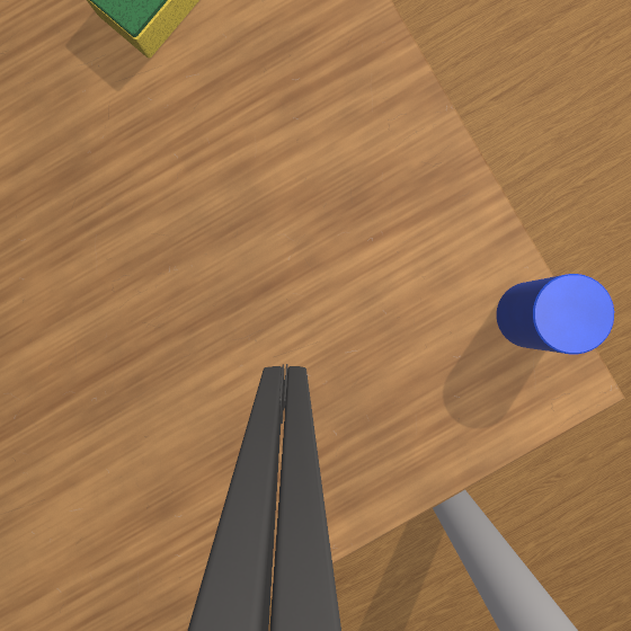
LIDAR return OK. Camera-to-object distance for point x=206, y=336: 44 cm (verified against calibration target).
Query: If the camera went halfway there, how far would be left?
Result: 22 cm
